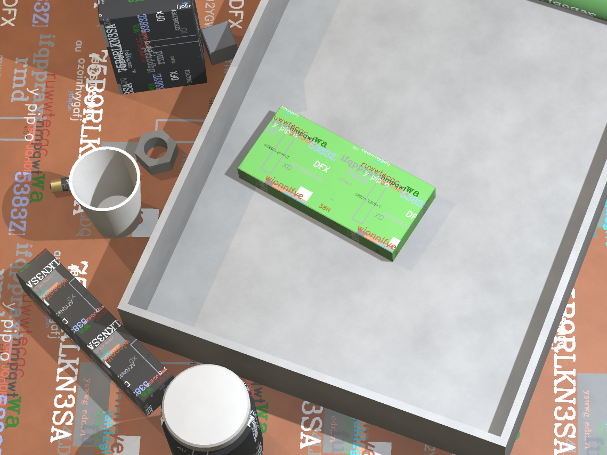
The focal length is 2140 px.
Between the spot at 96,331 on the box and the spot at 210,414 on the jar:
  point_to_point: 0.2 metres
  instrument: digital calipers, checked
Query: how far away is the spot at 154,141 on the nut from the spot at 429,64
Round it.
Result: 0.3 metres
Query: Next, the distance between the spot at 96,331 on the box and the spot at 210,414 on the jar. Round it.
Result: It's 0.2 metres, as stated.
